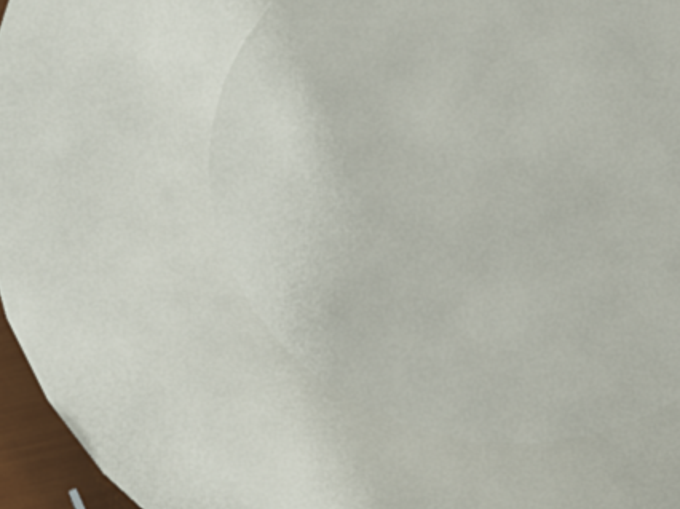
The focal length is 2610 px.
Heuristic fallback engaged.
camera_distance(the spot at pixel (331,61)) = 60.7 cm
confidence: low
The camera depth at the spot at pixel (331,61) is 56.8 cm.
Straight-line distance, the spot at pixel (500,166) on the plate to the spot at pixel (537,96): 1.9 cm.
